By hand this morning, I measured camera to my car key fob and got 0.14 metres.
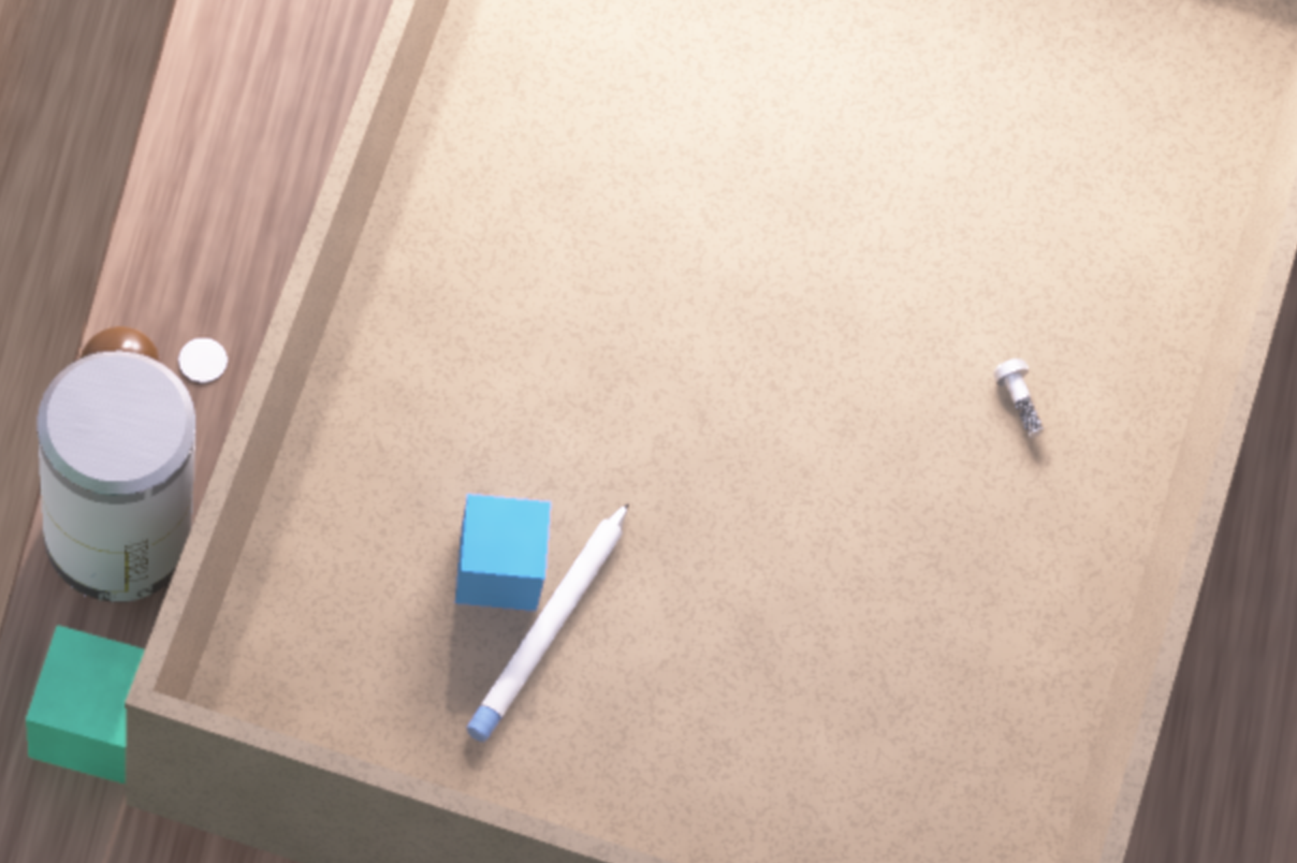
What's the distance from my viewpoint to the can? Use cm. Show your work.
Real size ≈ 6.3 cm
Edges: (41, 477), (192, 477)
Size in the image = 192 − 41 = 151 px
Focal length ≈ 3790 px
Depth = focal length × real size ÷ size in the image = 3790 × 6.3 ÷ 151 = 158.1 cm
